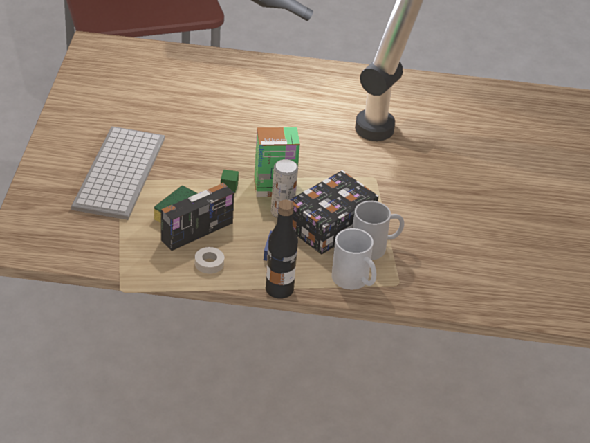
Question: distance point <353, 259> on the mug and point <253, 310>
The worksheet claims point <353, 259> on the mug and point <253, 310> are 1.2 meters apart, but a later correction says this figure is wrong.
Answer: The 3D distance between point <353, 259> on the mug and point <253, 310> comes to 1 meter.

